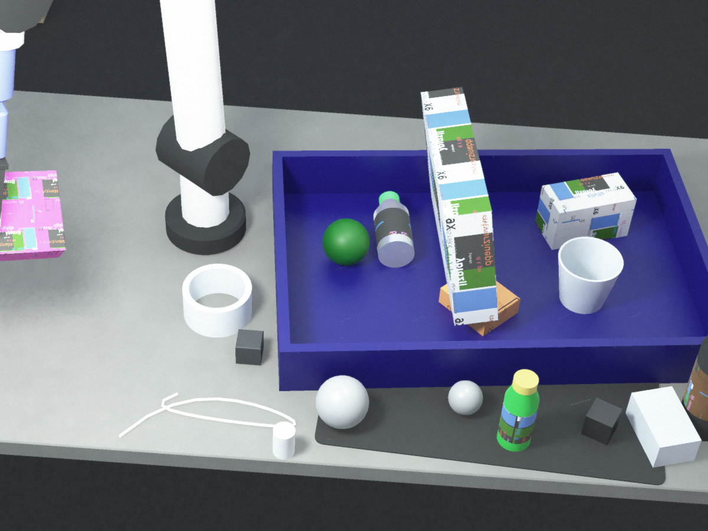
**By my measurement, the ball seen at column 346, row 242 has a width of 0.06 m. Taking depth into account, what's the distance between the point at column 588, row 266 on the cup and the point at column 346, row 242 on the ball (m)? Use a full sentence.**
Between the point at column 588, row 266 on the cup and the point at column 346, row 242 on the ball, the distance is 0.32 m.

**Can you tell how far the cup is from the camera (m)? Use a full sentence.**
In camera coordinates, the cup has a depth of 1.68 m.

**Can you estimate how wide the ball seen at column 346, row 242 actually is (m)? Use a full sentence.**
The width across the ball seen at column 346, row 242 works out to 0.06 m.

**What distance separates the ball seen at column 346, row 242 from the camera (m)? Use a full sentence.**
The ball seen at column 346, row 242 is at a depth of 1.65 m.

